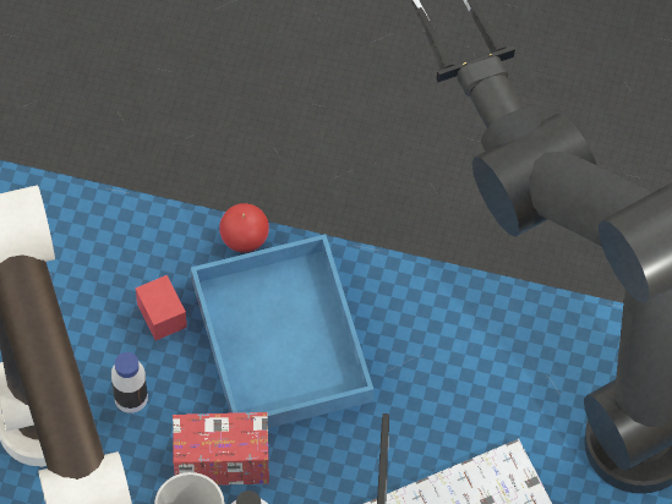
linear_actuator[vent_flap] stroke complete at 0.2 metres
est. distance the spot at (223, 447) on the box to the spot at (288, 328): 0.2 metres
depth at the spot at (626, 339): 4.1 metres
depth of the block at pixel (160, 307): 4.5 metres
